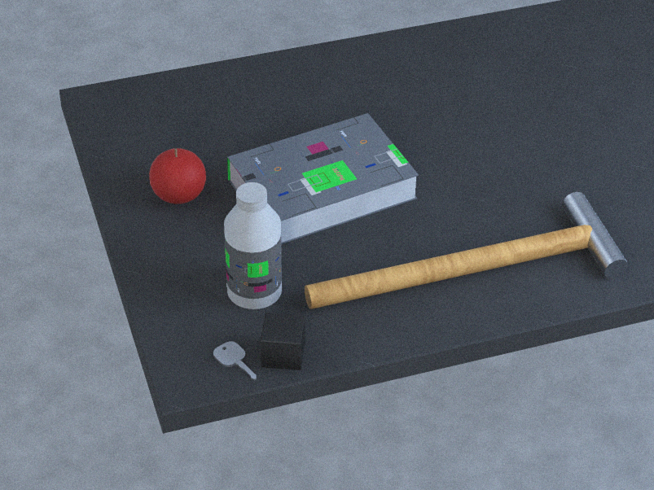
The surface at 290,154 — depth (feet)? 5.8 ft
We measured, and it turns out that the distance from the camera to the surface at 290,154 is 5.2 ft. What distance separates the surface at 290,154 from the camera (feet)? 5.2 ft
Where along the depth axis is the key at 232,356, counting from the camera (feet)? 4.7 ft
